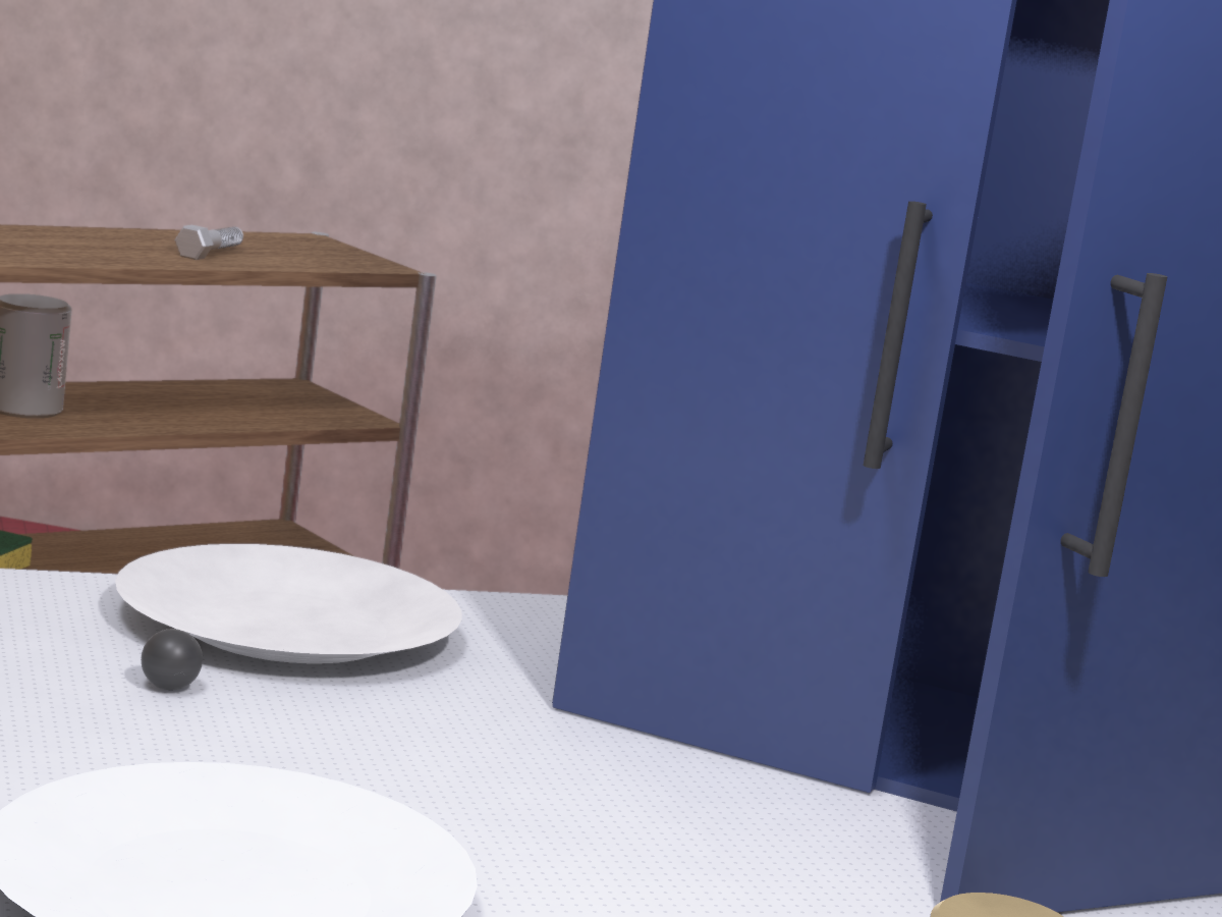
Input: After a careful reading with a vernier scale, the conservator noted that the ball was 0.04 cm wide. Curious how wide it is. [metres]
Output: Roughly 0.04 m. The 0.04 cm figure must have the wrong number or unit.
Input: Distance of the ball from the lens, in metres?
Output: I'd say 1.51 m.
